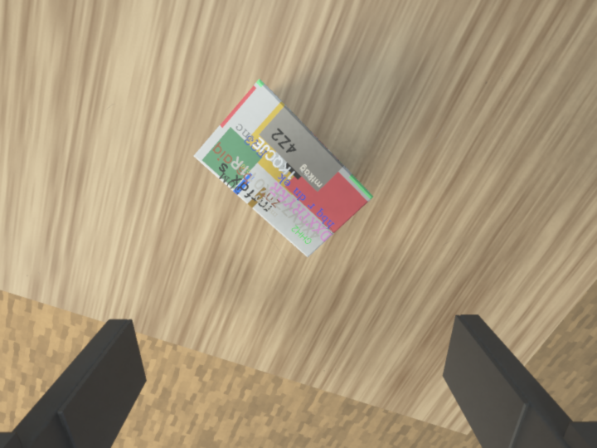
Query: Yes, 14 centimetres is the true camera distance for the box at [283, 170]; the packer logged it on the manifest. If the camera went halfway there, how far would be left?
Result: 7 centimetres
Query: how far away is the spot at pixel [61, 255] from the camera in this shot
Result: around 23.6 centimetres
